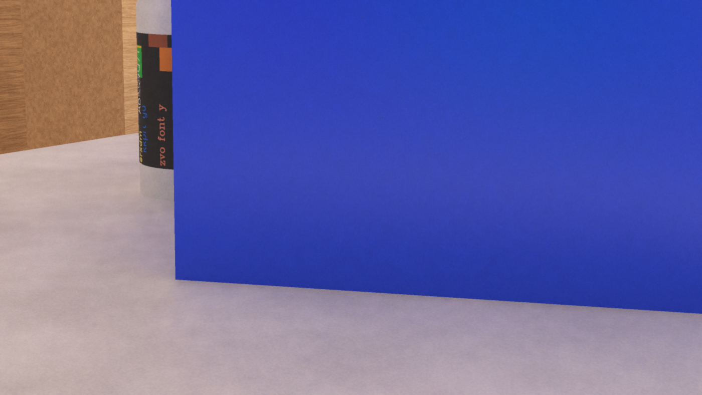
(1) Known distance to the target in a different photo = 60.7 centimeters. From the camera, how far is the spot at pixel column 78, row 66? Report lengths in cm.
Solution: Approximately 252.9 centimeters.
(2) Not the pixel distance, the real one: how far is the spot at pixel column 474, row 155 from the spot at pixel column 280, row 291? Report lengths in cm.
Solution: Approximately 7.9 centimeters.
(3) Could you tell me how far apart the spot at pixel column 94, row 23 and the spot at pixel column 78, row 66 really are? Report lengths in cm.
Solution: Approximately 13 centimeters.
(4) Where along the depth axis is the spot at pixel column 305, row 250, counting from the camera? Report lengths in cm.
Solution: Approximately 32.9 centimeters.
